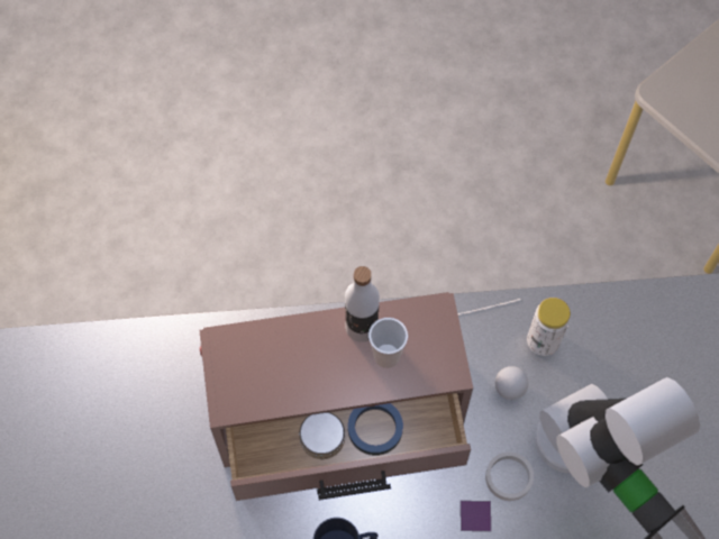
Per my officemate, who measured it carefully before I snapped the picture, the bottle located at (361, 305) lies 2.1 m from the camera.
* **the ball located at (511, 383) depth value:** 2.41 m
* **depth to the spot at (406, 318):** 2.26 m
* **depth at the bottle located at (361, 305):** 2.1 m
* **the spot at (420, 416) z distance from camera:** 2.3 m
